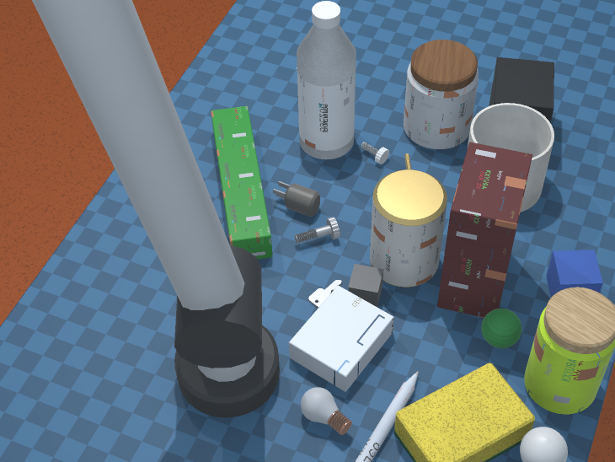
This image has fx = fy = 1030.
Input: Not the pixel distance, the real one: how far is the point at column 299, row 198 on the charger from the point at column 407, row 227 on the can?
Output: approximately 16.8 cm
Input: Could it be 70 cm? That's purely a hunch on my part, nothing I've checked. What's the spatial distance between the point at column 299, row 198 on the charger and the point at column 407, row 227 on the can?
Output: approximately 16.8 cm
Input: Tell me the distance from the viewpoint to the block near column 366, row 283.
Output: approximately 105.6 cm
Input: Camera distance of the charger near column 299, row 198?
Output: approximately 113.5 cm
